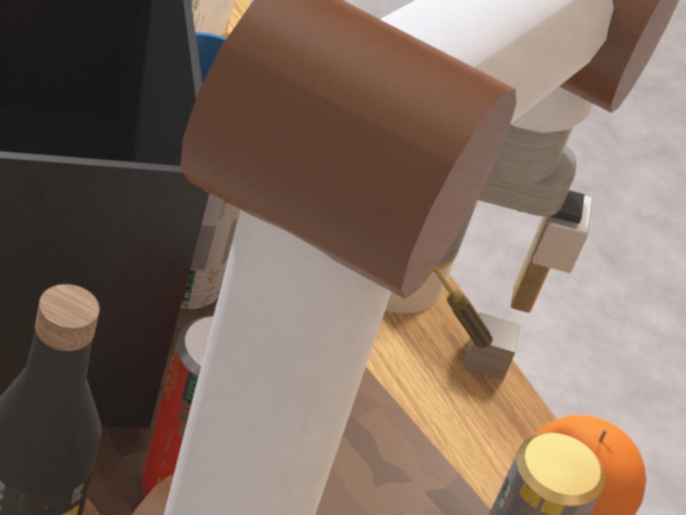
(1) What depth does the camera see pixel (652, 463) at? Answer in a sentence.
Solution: The camera is separated from pixel (652, 463) by 2271 mm.
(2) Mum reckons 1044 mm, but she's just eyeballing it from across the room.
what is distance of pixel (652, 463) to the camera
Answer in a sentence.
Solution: Along the camera's viewing axis, pixel (652, 463) is 2271 mm out.
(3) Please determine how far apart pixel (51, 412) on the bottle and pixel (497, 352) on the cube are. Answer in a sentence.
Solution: A string stretched from pixel (51, 412) on the bottle to pixel (497, 352) on the cube would measure 410 mm.
